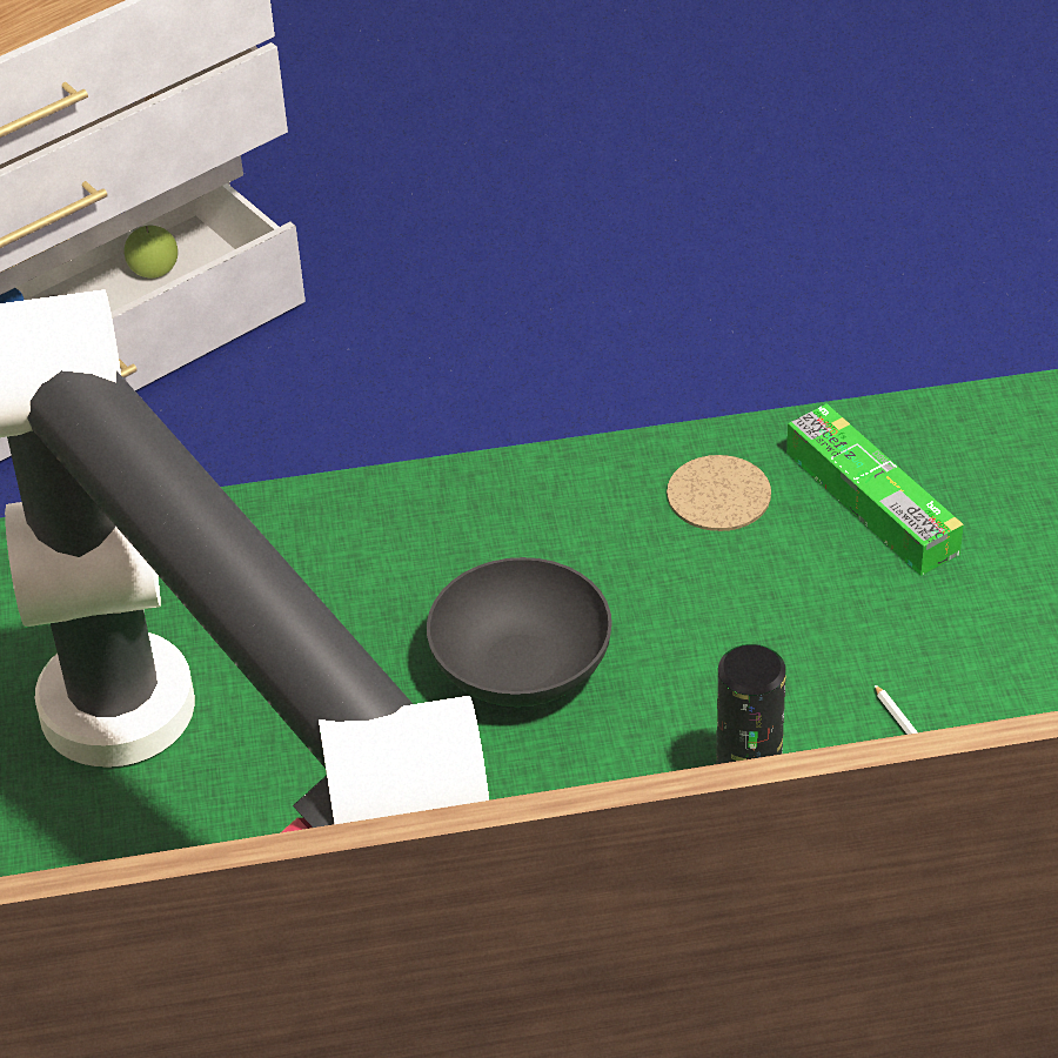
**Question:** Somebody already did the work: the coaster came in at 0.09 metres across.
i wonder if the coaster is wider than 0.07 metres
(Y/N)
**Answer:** Y

